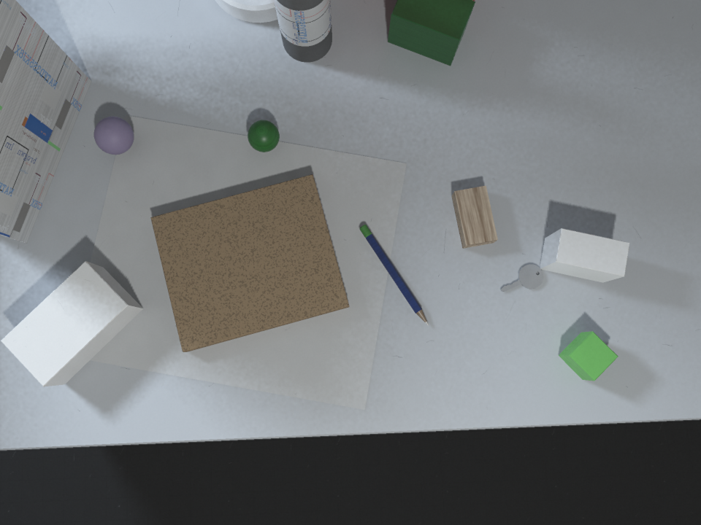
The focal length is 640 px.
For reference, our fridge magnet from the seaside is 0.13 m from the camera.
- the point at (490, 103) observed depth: 0.753 m.
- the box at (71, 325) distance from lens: 0.661 m.
